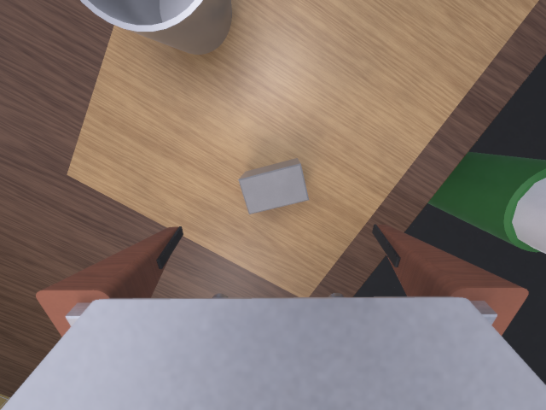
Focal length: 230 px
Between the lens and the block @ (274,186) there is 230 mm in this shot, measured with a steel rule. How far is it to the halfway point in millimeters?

115 mm

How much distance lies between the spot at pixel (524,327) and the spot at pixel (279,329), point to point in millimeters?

2425 mm

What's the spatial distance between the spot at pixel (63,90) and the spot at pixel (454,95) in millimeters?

423 mm

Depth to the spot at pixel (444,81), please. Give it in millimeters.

244 mm

